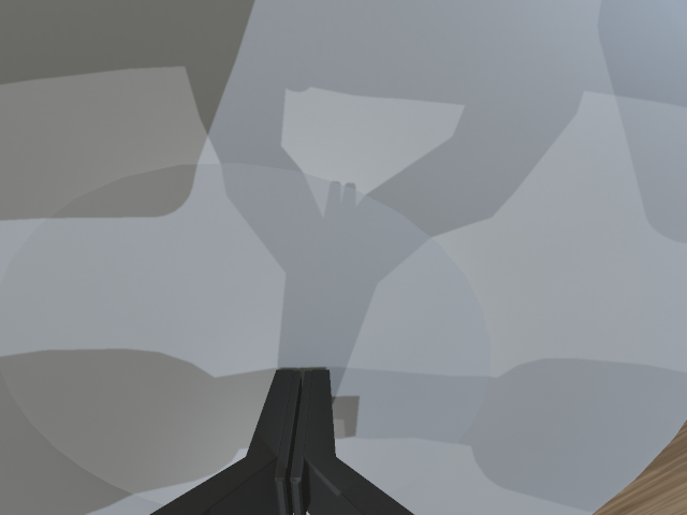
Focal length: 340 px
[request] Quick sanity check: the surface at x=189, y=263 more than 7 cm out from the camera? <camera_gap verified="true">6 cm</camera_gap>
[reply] No
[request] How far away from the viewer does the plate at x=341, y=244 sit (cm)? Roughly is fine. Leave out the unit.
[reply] 6
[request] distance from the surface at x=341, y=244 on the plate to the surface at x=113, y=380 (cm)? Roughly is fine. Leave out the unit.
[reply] 6
